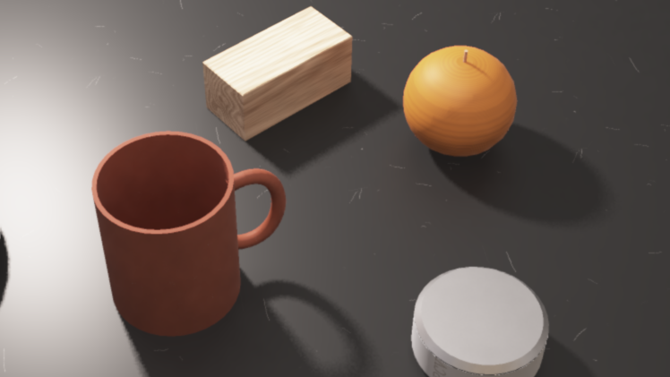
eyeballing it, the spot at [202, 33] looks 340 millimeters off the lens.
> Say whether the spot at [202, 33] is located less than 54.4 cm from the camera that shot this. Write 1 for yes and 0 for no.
0
